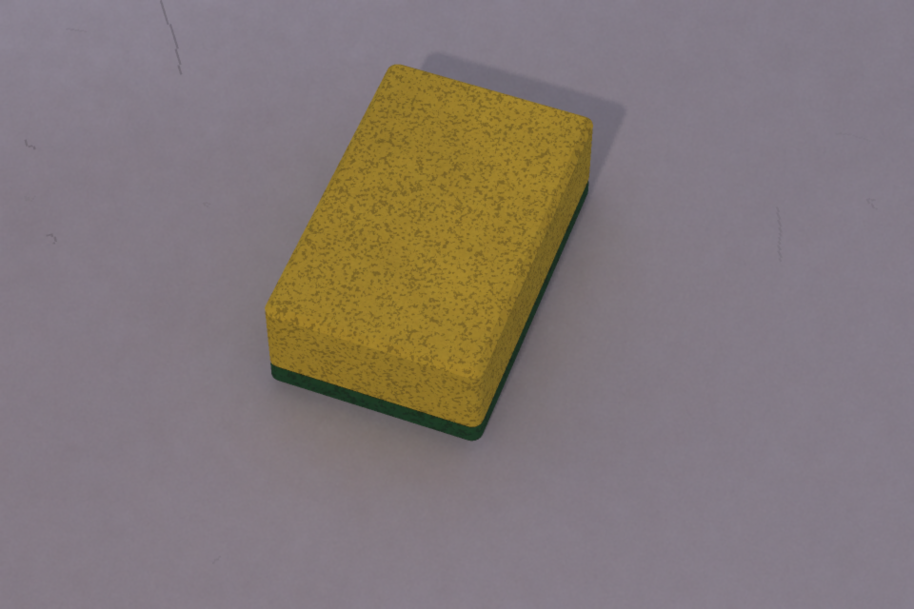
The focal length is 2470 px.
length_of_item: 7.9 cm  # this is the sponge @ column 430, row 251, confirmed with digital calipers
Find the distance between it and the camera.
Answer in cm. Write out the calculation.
True span = 7.9 cm (given)
Edge pixels: (358, 406), (495, 92)
Span in pixels = √((495 − 358)² + (406 − 92)²) = 343 px
Distance from the camera = focal length × true span / span in pixels = 2470 × 7.9 / 343 = 56.9 cm
